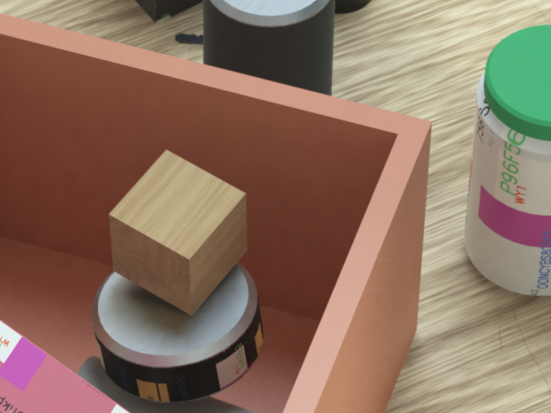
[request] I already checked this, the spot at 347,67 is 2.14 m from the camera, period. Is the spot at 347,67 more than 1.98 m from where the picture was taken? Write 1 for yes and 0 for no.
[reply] 1
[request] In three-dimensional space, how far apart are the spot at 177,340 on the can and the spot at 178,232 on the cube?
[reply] 0.07 m
